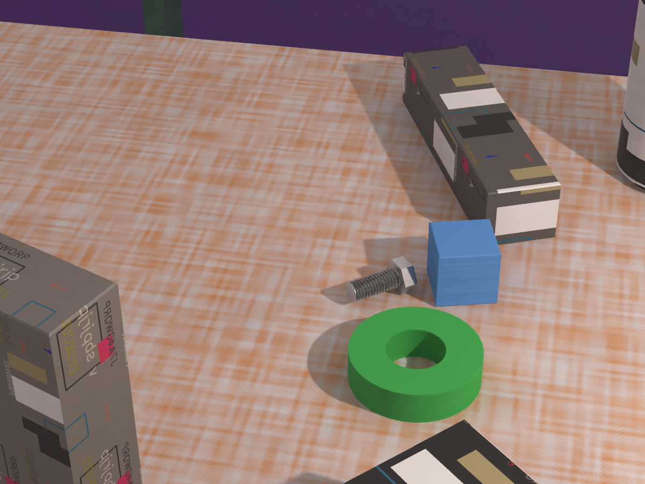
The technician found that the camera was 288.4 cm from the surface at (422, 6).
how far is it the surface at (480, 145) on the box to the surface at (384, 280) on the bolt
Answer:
13.4 cm
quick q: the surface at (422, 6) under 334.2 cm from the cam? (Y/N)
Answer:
Y
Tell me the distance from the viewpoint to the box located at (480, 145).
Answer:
88.5 cm
